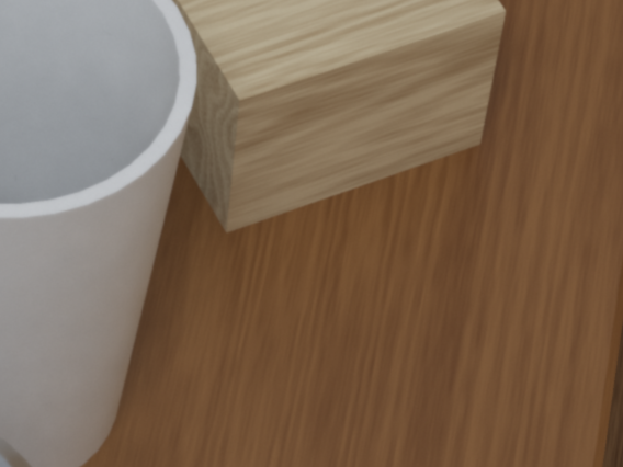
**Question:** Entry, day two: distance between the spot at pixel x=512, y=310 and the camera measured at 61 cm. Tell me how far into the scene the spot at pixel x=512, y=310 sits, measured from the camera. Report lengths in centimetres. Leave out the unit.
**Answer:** 61

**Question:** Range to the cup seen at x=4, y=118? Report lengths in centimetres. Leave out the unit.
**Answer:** 56.5

